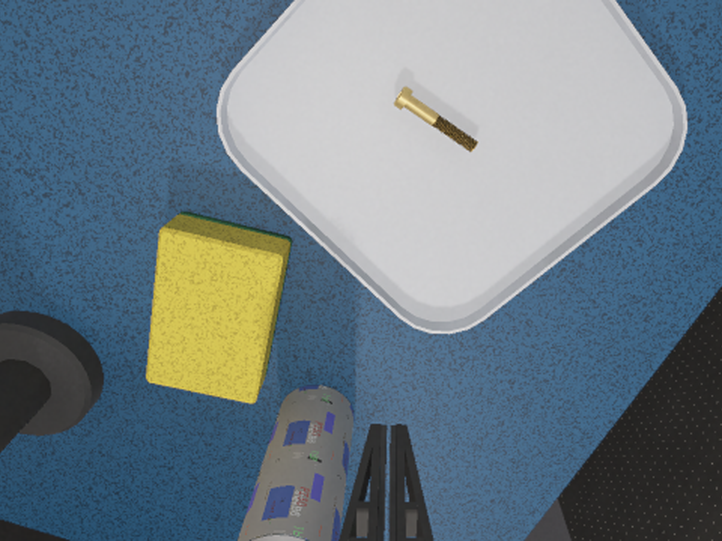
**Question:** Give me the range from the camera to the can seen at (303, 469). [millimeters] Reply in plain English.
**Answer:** In camera coordinates, the can seen at (303, 469) has a depth of 319 mm.

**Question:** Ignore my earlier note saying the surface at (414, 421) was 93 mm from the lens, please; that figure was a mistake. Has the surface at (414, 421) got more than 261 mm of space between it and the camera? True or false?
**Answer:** true

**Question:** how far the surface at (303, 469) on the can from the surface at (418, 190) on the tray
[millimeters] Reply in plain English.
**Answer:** From the surface at (303, 469) on the can to the surface at (418, 190) on the tray it is 175 mm.

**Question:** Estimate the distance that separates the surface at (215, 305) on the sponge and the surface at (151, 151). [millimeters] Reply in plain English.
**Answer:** A straight line from the surface at (215, 305) on the sponge to the surface at (151, 151) would be 99 mm long.

